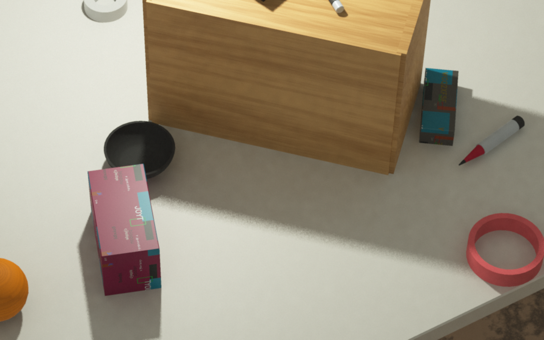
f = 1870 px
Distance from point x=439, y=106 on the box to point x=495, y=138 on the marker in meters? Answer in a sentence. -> The vector from point x=495, y=138 on the marker to point x=439, y=106 on the box has a length of 0.08m.
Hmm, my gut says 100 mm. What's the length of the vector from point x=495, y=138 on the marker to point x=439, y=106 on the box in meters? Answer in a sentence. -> As the crow flies, point x=495, y=138 on the marker to point x=439, y=106 on the box is 0.08m.
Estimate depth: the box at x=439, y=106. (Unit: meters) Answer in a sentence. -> The distance between the lens and the box at x=439, y=106 is 2.33m.
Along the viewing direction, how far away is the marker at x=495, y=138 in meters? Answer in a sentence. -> Along the camera's viewing axis, the marker at x=495, y=138 is 2.31m out.
